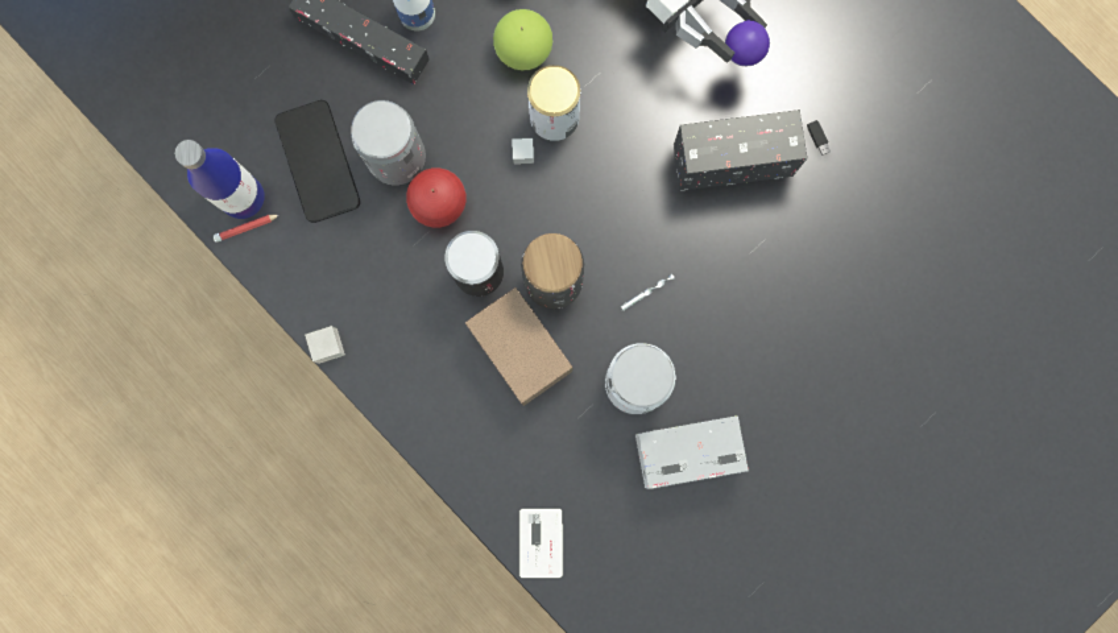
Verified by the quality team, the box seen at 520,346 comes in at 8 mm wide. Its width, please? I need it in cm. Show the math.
8 mm can't be right, so I'll go by the picture.
Depth ≈ 151.2 cm
Endpoints: (495, 363), (545, 328)
Size in pixels = √((545 − 495)² + (363 − 328)²) = 61 px
Focal length ≈ 1210 px
Actual size = depth × size in pixels / focal length = 151.2 × 61 / 1210 = 7.6 cm
